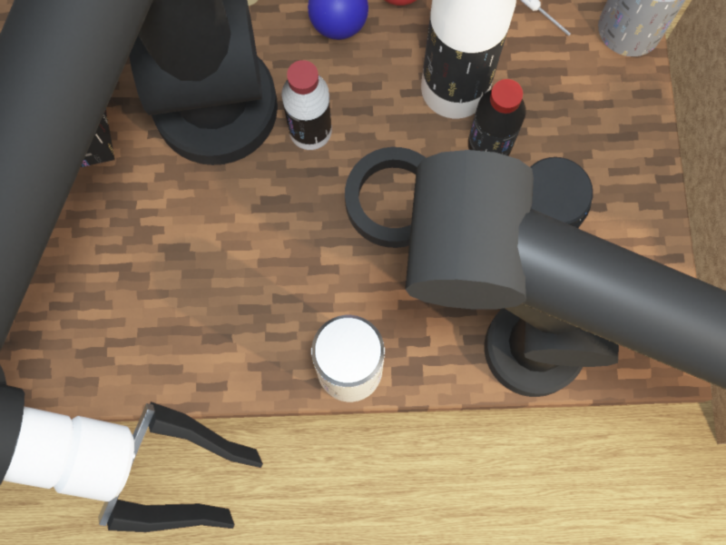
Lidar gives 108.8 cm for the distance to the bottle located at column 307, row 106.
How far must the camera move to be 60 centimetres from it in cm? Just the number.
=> 48.8
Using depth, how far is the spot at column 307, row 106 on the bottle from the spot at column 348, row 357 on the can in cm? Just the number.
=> 31
